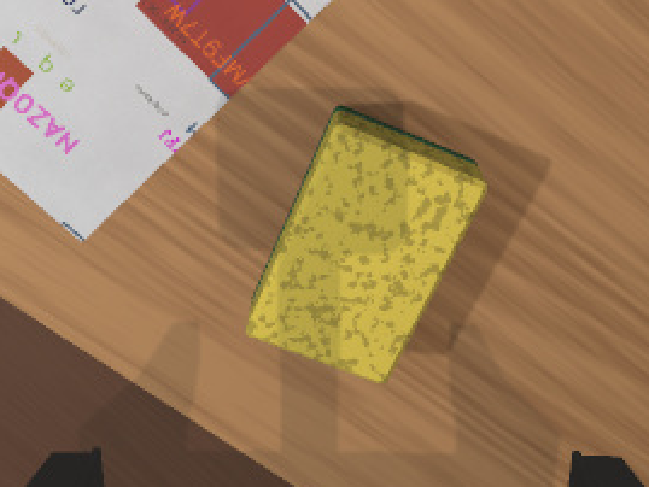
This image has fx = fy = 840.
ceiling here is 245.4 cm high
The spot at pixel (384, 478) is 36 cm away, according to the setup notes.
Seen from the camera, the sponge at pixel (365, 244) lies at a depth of 28.6 cm.
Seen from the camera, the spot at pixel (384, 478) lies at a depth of 36 cm.
